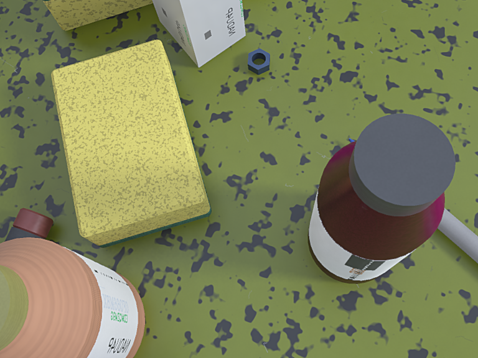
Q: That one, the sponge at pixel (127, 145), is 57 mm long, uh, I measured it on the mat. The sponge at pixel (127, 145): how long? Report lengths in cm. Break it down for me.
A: Real size = 5.7 cm (from the question)
There's nothing to calculate: the length is 5.7 cm.
